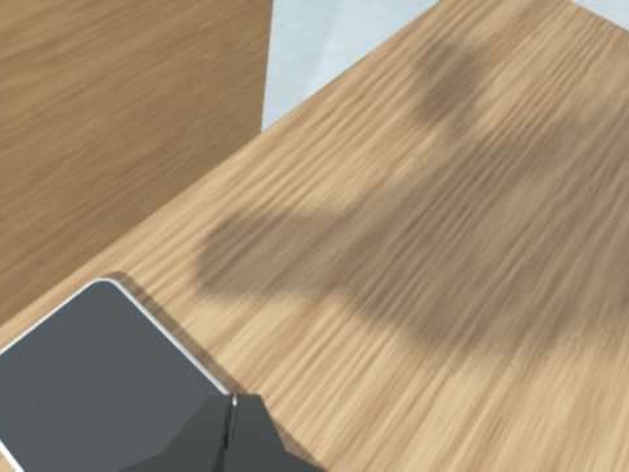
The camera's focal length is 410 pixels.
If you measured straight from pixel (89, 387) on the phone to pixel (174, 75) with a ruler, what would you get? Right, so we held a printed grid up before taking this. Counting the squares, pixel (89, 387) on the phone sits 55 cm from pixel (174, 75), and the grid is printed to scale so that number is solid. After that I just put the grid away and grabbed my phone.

It comes to 55 cm.

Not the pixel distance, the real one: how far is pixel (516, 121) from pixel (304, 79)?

153.8 cm

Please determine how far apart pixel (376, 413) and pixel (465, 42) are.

32.6 cm

